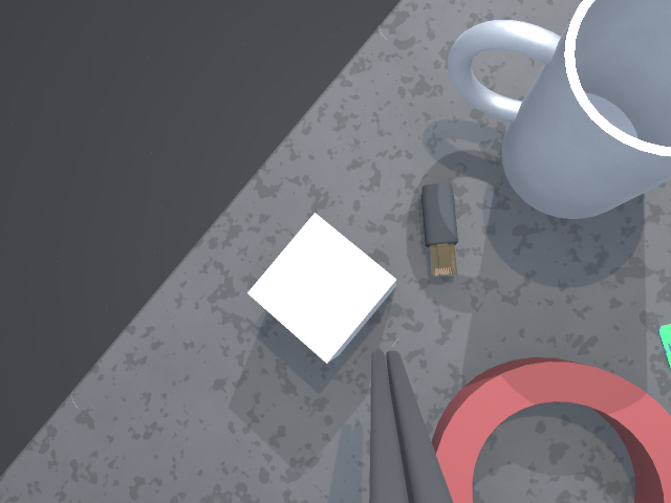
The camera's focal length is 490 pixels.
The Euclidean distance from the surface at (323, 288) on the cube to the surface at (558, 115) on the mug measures 4.3 inches.
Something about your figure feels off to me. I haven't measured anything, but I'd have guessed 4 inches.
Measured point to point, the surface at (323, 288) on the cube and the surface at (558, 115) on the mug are 4.3 inches apart.
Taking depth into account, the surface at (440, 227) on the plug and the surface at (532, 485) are 5 inches apart.
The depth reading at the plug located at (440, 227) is 9.2 inches.
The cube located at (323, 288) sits 8.1 inches from the camera.
